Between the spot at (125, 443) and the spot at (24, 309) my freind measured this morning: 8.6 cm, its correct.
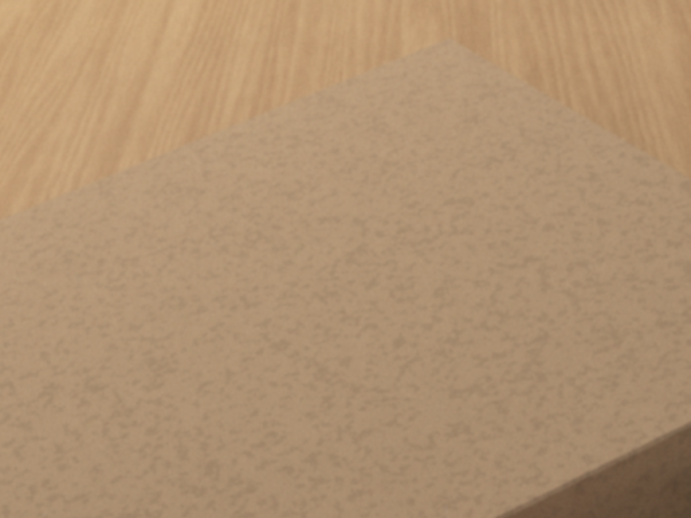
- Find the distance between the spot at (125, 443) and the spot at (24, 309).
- You said it's 8.6 cm.
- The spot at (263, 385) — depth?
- It's 38.6 cm away.
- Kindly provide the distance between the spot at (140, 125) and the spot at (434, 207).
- 20 cm
